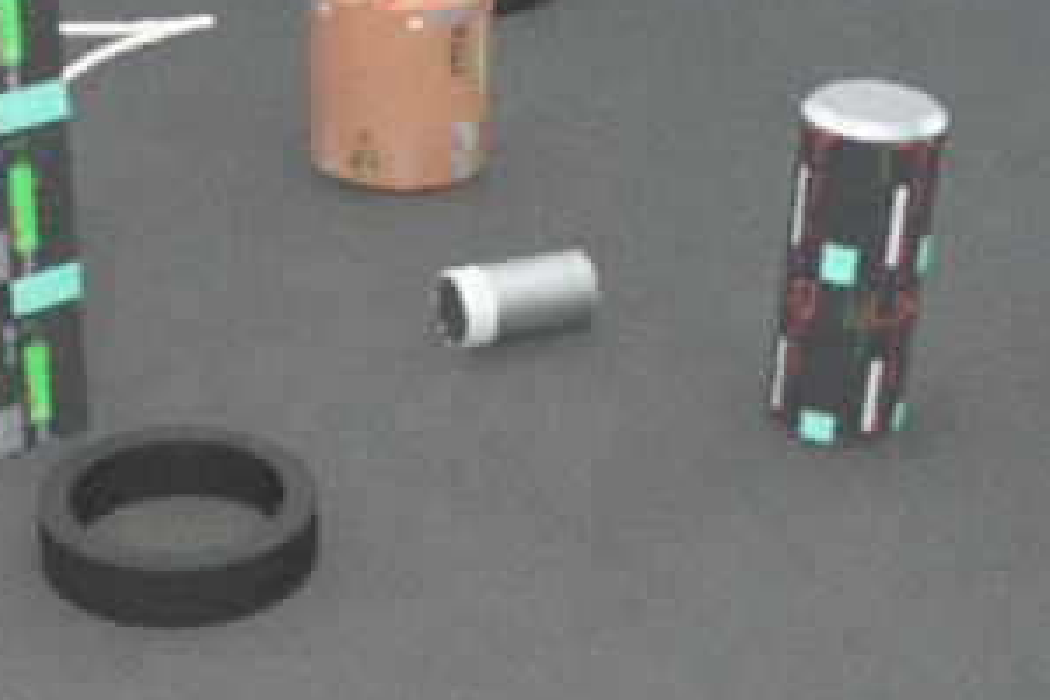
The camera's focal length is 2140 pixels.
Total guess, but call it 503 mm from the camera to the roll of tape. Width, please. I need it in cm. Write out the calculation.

Distance: about 73.3 cm
Edge pixels: (40, 526), (316, 526)
Size in the image = 316 - 40 = 276 px
True size = distance * size in the image / focal length = 73.3 * 276 / 2140 = 9.5 cm
